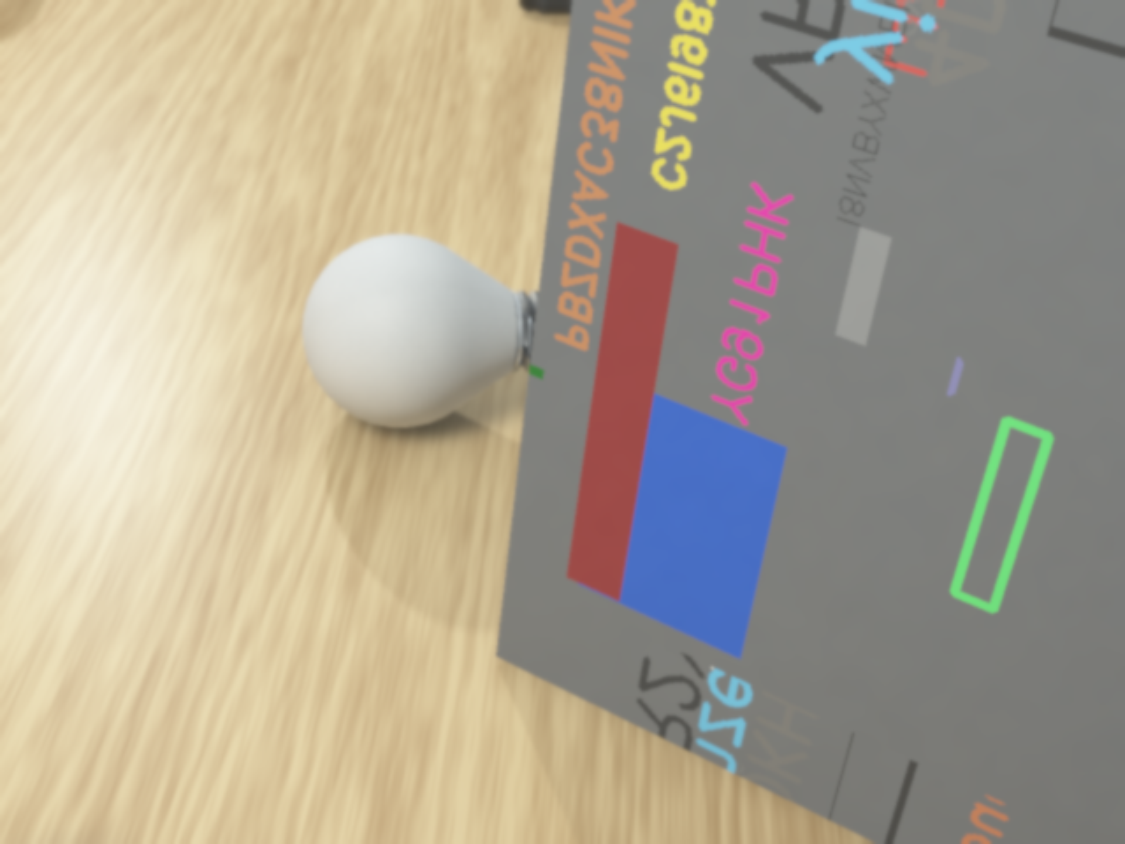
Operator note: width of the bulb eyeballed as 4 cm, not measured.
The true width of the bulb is 3.3 cm.
